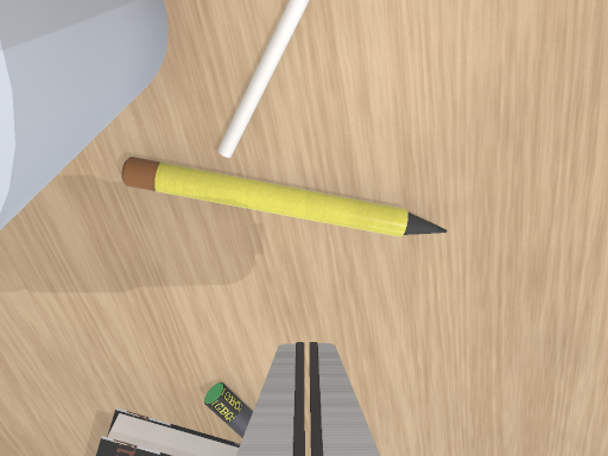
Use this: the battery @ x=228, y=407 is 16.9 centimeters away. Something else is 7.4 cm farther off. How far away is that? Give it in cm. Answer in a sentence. That comes to 24.3 cm.
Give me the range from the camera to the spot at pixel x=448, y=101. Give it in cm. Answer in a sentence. The camera is 12.2 cm from the spot at pixel x=448, y=101.
